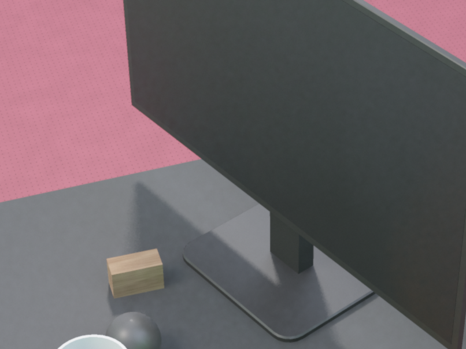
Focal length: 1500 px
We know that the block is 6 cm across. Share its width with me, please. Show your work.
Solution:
Real size = 6.0 cm (your figure)
So the width is 6.0 cm.
